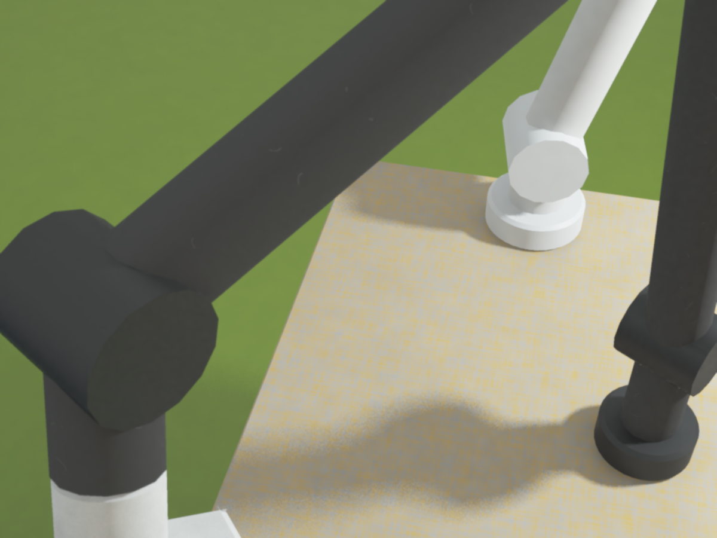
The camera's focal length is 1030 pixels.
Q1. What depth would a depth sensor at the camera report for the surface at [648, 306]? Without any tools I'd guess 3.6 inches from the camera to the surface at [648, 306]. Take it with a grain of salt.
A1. That's 30.8 inches.

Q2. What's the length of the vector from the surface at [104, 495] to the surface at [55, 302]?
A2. They're about 3.4 inches apart.

